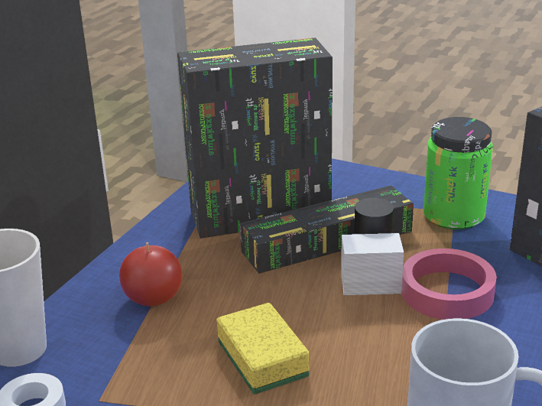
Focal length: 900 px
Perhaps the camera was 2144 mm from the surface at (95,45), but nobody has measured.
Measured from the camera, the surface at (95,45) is 4181 mm away.
